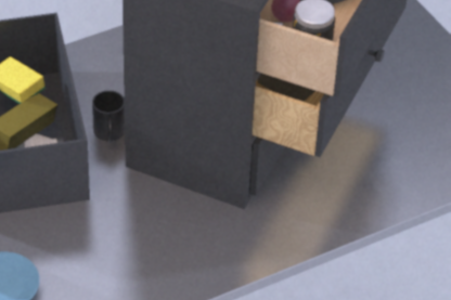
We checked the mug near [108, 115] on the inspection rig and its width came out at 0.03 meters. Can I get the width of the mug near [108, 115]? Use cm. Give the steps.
Actual size = 3.0 cm (your figure)
Answer: 3.0 cm
